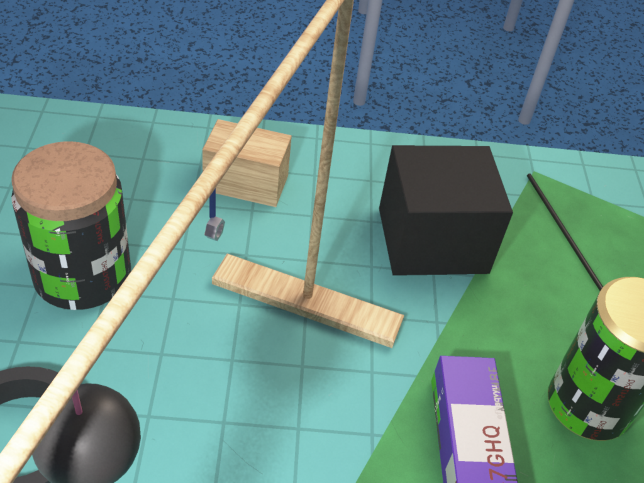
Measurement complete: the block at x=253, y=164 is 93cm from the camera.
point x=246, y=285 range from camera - 87cm.
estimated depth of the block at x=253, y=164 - 93cm.
